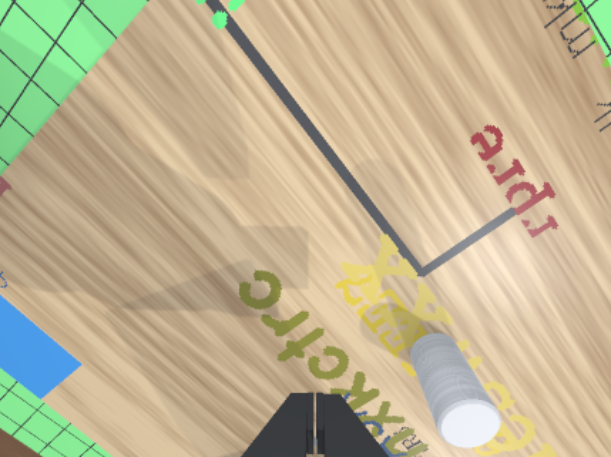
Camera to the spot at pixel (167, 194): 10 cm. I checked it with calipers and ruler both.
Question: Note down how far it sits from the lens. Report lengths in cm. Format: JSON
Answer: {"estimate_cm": 10}

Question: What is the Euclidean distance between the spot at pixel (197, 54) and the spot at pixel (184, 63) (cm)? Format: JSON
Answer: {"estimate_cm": 0.4}

